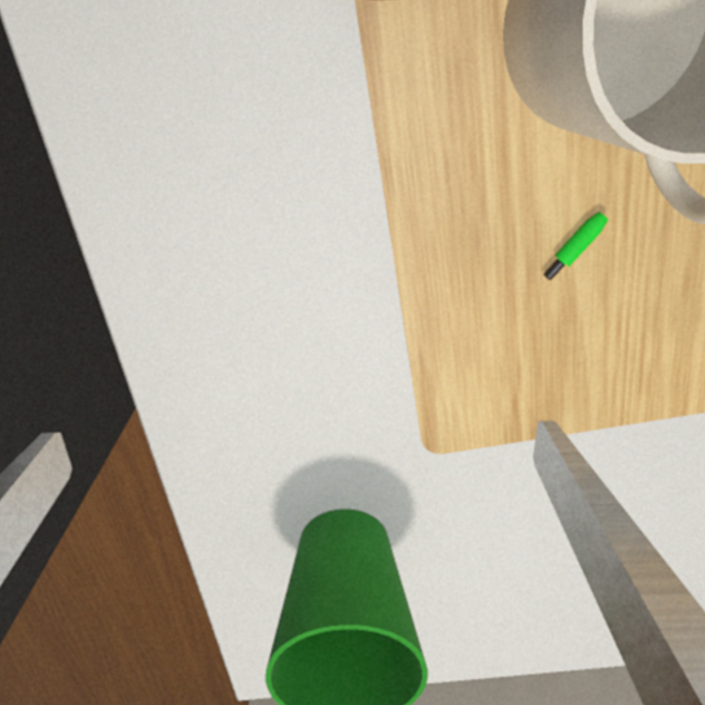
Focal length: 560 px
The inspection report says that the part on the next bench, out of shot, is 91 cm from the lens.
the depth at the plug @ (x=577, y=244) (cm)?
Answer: It's roughly 28 cm from the lens.
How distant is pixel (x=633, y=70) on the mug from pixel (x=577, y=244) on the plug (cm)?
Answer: Close to 8 cm.
